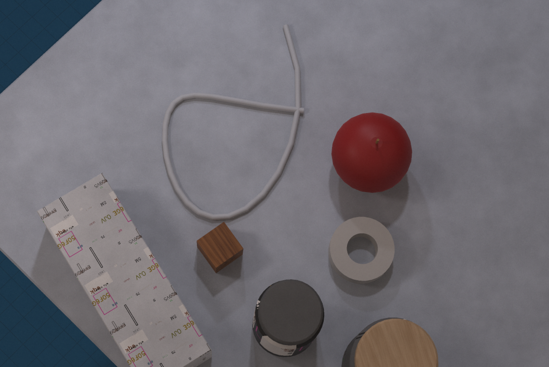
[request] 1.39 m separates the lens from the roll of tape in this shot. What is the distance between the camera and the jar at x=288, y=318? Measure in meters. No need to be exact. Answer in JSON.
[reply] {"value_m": 1.26}
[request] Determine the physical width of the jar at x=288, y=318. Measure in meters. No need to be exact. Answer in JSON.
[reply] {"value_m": 0.07}
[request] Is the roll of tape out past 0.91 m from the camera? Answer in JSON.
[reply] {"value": true}
